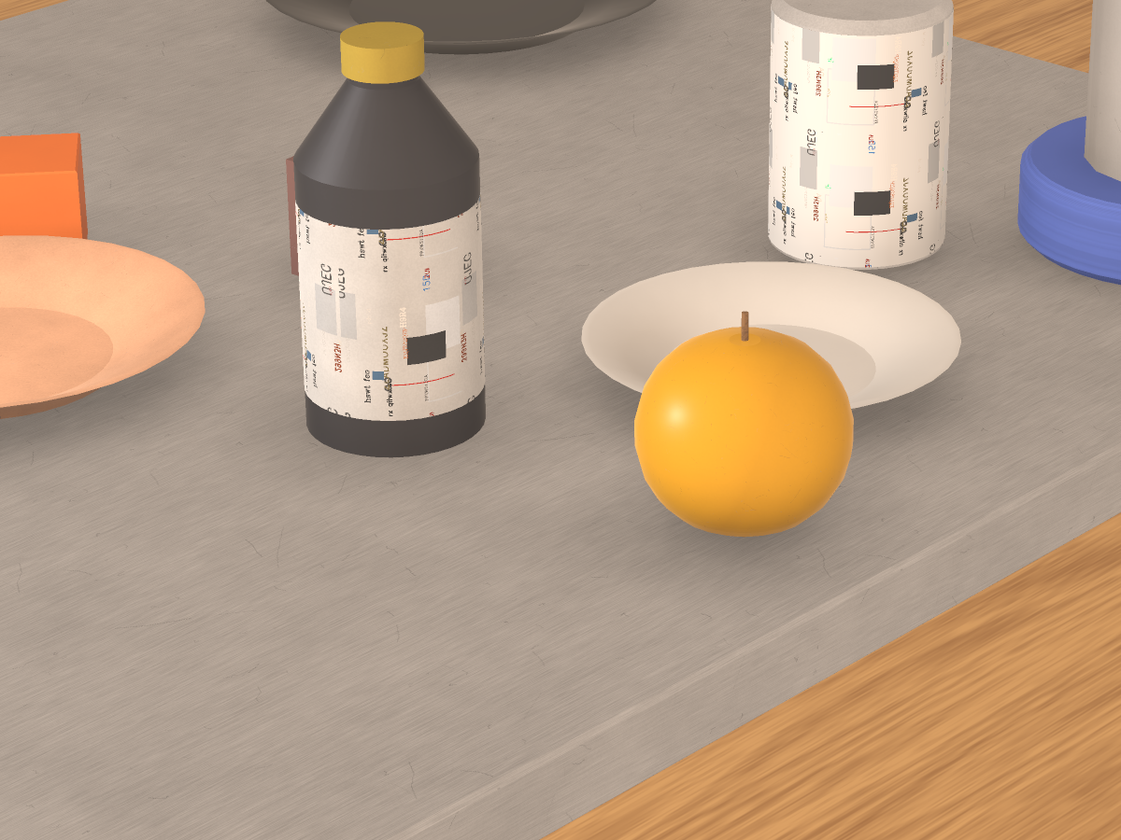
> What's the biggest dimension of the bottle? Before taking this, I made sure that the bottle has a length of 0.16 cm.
0.16 cm can't be right. It looks like about 0.16 metres.
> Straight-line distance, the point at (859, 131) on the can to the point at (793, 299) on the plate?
Roughly 0.08 metres in a straight line.
